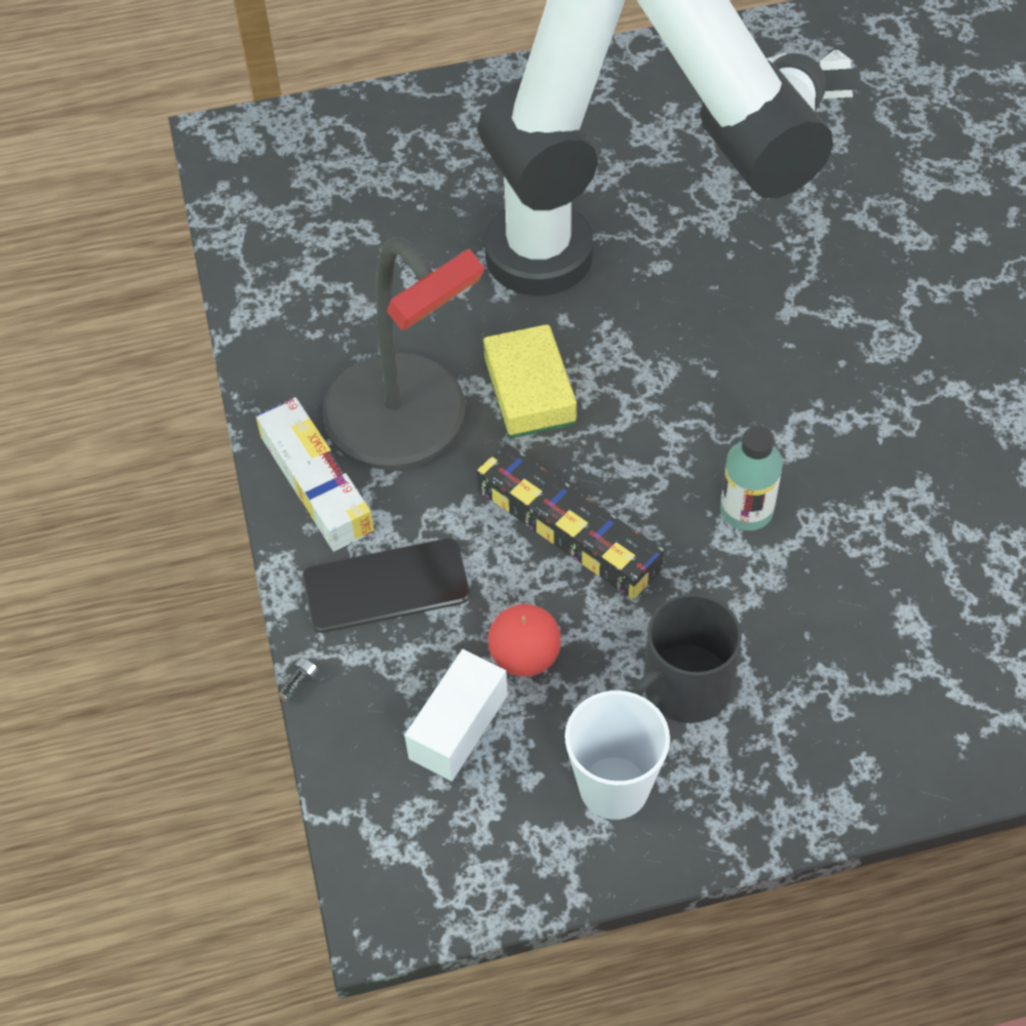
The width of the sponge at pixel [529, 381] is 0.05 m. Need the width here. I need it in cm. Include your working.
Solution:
True size = 5.0 cm, as given
Answer: 5.0 cm
